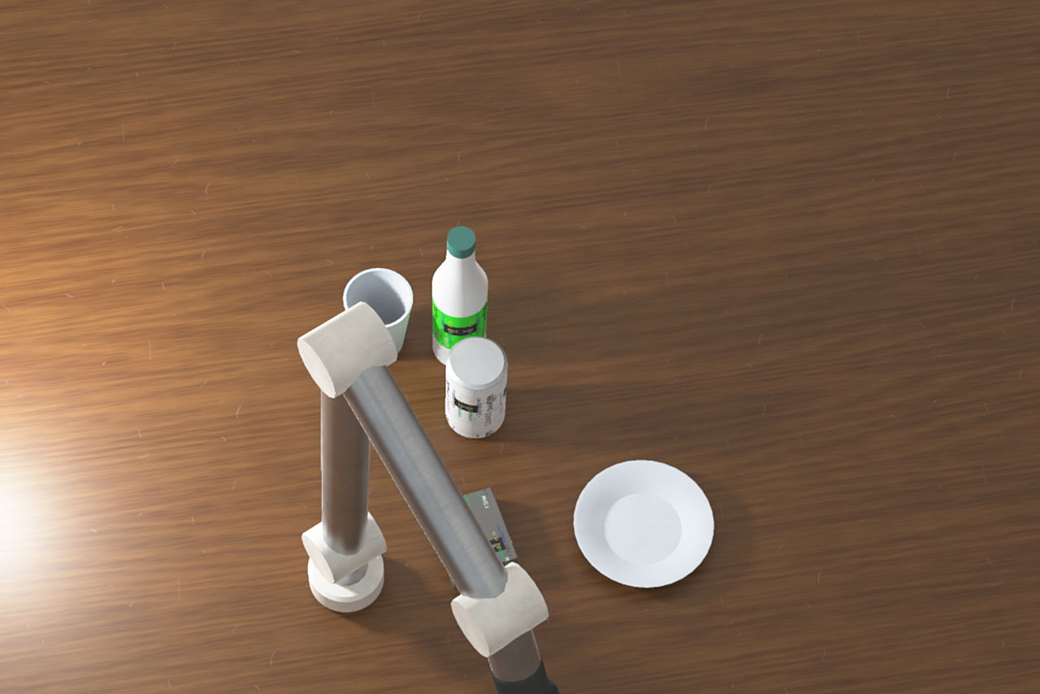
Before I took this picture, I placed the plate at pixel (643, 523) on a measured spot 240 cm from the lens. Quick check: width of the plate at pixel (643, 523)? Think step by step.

Depth ≈ 240.0 cm (as stated)
Edges: (574, 523), (712, 523)
Span in pixels = 712 - 574 = 138 px
Focal length ≈ 2630 px
Real span = depth · span in pixels / focal length = 240.0 · 138 / 2630 = 12.6 cm
